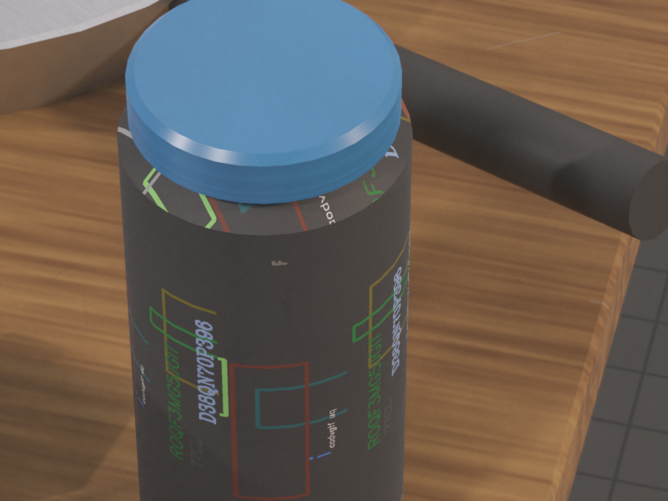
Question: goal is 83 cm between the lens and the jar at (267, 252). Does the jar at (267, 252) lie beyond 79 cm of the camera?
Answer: no

